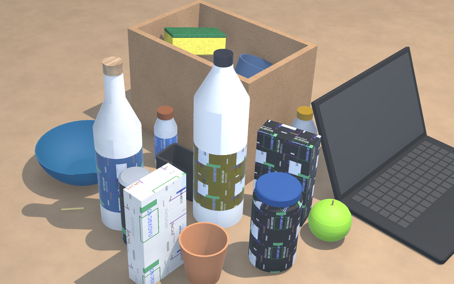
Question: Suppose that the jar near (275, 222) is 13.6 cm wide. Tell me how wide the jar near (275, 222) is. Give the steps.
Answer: Real span = 13.6 cm (your figure)
There's nothing to calculate: the width is 13.6 cm.
